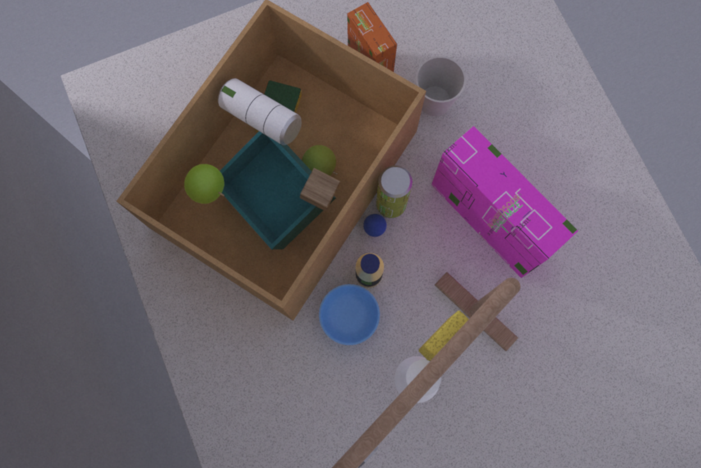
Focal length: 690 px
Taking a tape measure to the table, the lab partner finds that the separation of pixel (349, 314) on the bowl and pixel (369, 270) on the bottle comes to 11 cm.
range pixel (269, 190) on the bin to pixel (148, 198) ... 17.8 cm.
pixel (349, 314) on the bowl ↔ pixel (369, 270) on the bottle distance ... 11 cm.
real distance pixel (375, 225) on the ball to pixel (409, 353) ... 19.7 cm.
